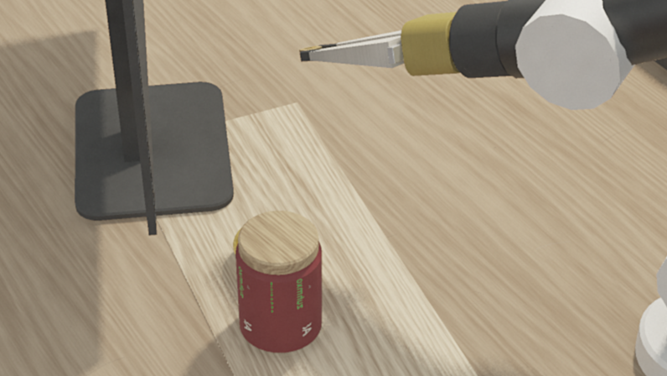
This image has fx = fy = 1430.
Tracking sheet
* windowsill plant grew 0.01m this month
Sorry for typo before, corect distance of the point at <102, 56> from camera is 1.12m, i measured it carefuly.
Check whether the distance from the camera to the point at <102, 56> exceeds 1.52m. nope
